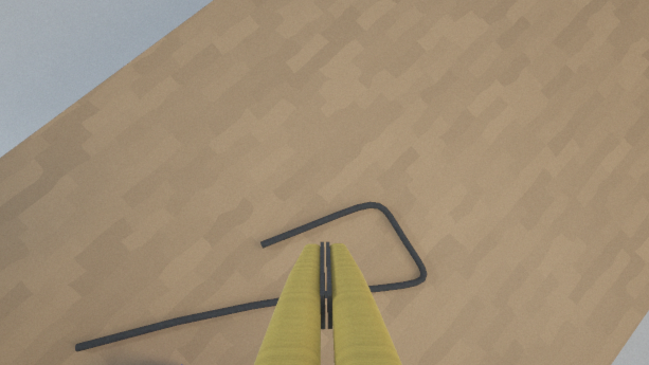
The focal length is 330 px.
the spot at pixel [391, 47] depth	34.8 centimetres
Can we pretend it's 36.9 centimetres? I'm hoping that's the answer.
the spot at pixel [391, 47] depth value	34.8 centimetres
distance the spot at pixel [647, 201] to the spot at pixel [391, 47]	32.9 centimetres
